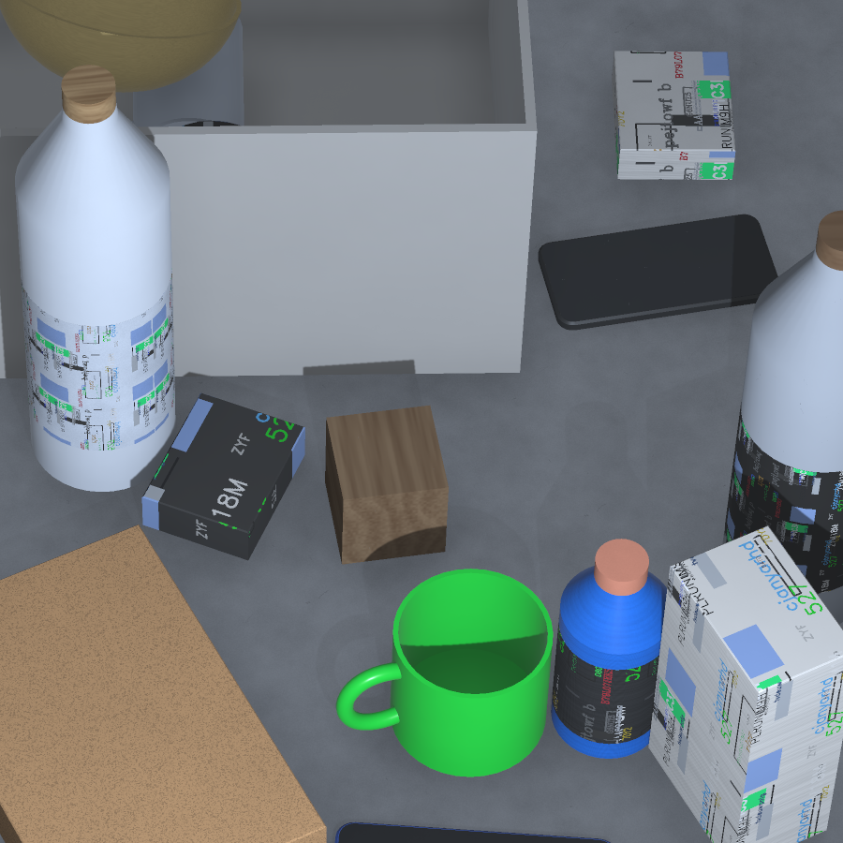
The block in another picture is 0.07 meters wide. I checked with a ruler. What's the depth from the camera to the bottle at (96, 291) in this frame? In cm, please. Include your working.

Real size ≈ 8.7 cm
Opposite edges: (21, 280), (172, 276)
Apparent size = √((172 - 21)² + (280 - 276)²) = 151 px
Focal length ≈ 4510 px
Distance = focal length · real size / apparent size = 4510 · 8.7 / 151 = 259.8 cm
